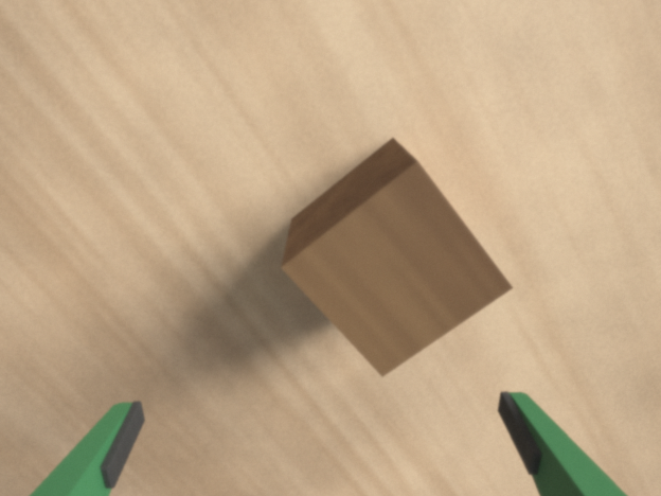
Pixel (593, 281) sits 125 millimeters from the camera.
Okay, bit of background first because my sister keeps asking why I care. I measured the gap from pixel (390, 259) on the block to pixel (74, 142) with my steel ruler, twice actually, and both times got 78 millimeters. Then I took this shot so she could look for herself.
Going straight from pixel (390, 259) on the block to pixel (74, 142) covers 78 millimeters.
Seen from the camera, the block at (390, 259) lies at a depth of 89 millimeters.
